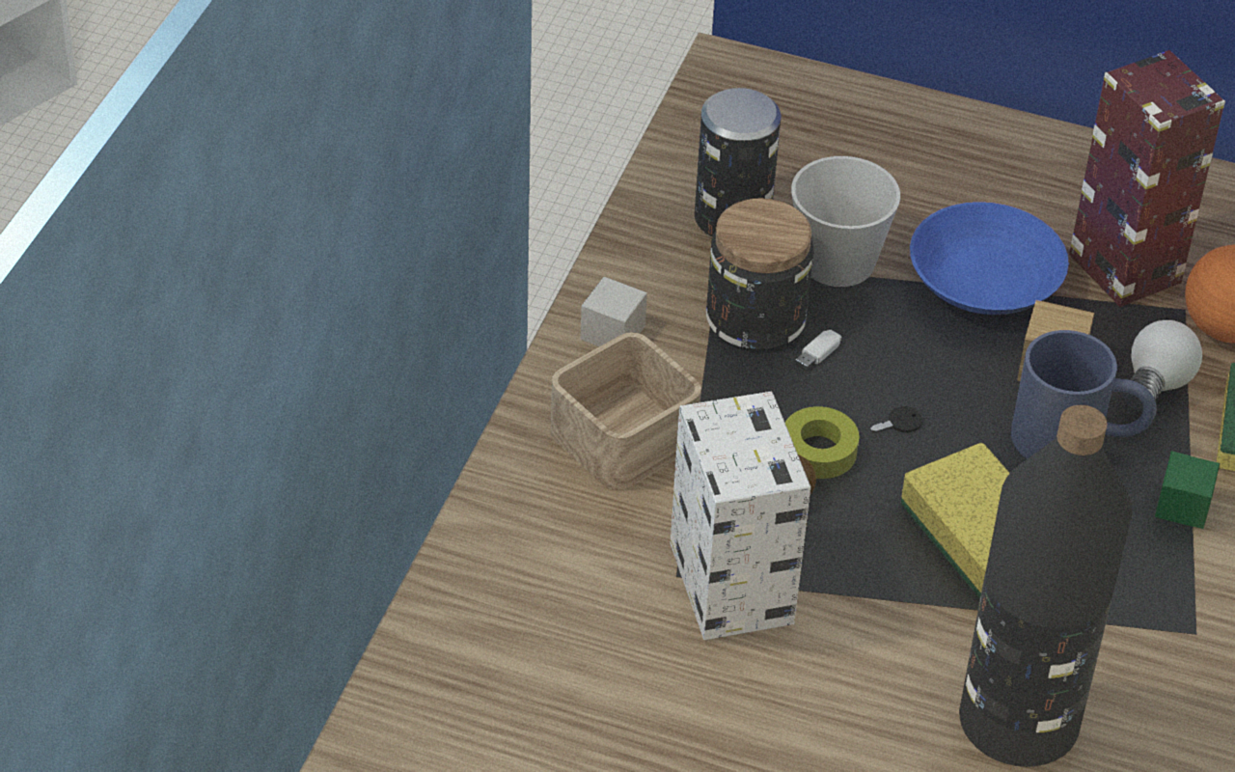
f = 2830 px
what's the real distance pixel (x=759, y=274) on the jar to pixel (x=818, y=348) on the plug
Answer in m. 0.09
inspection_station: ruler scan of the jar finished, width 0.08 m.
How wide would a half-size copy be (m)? 0.04
